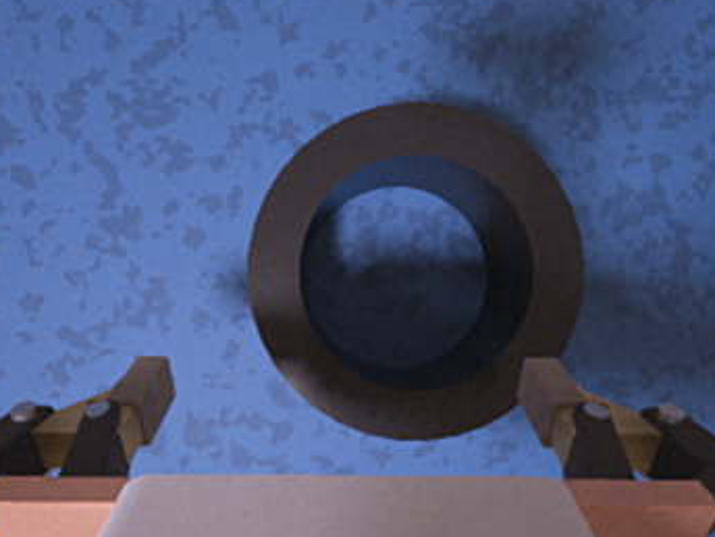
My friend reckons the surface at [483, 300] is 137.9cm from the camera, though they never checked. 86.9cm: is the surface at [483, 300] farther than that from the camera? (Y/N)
N
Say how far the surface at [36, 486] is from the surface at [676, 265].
23.4cm
